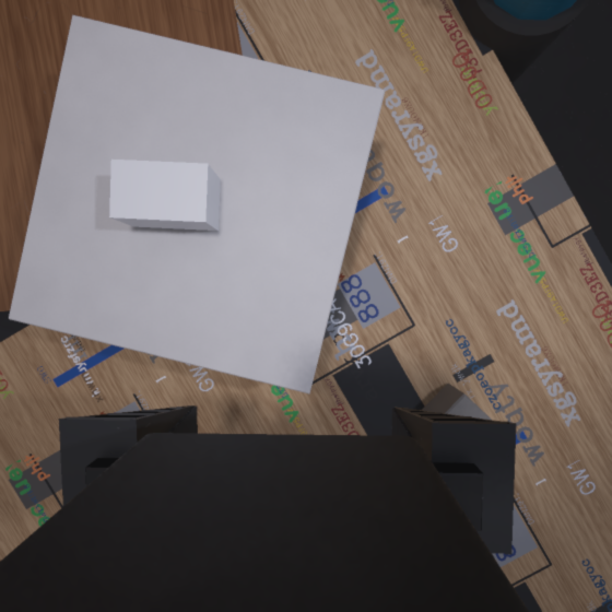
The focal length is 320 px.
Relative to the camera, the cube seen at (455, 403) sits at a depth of 0.231m.
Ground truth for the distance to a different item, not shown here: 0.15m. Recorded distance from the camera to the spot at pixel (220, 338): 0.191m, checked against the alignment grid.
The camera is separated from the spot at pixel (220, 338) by 0.191m.
